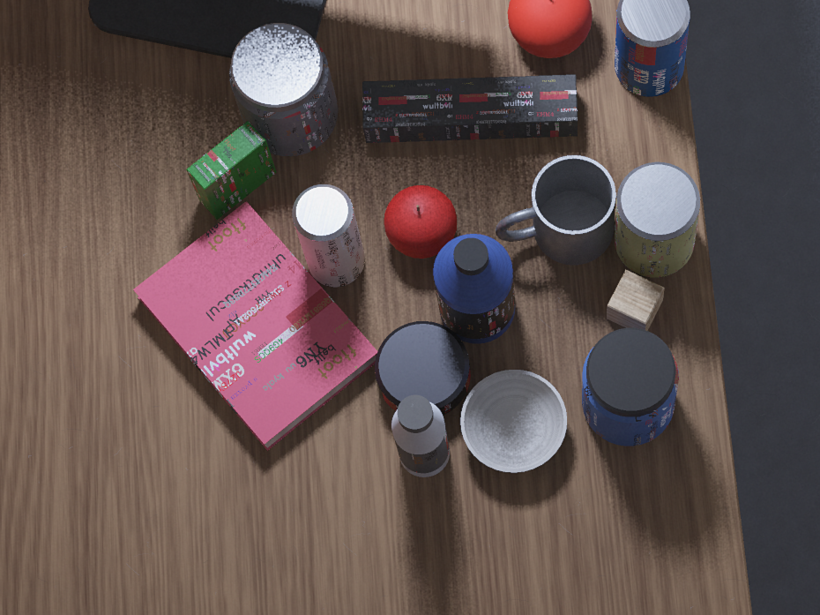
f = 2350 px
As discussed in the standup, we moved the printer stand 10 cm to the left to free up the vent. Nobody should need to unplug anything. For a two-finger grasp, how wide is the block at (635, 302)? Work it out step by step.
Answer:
Depth ≈ 211.7 cm
Endpoints: (614, 292), (655, 312)
Span in the image = √((655 - 614)² + (312 - 292)²) = 46 px
Physical span = depth × span in the image / focal length = 211.7 × 46 / 2350 = 4.1 cm
